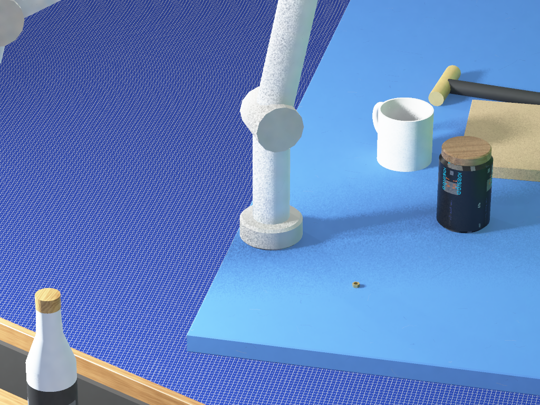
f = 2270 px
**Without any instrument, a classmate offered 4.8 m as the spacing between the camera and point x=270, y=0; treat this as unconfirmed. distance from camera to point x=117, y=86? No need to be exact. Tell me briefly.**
Point x=117, y=86 sits about 5.6 m away.

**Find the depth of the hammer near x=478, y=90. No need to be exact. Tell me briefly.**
Roughly 3.8 m.

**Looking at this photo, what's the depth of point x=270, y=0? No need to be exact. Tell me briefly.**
Close to 6 m.

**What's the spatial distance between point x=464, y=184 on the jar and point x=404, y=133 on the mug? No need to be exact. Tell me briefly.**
Looks like 0.2 m.

